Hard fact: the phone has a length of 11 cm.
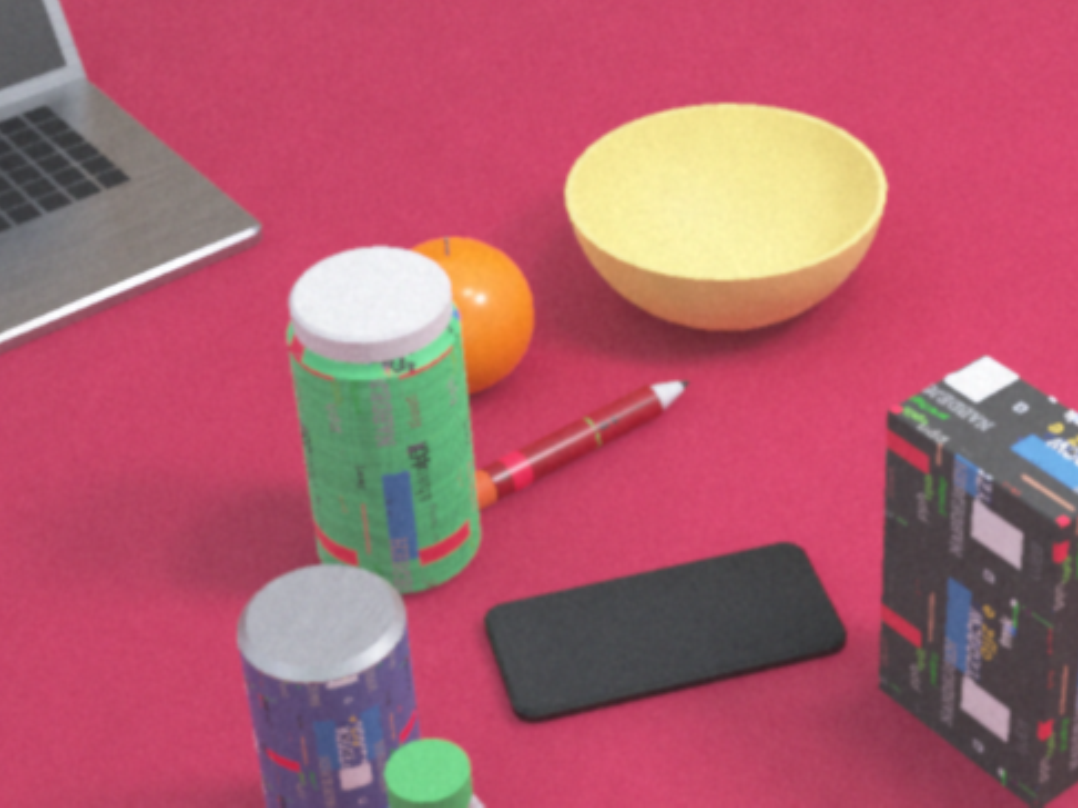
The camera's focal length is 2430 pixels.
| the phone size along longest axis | 11 cm |
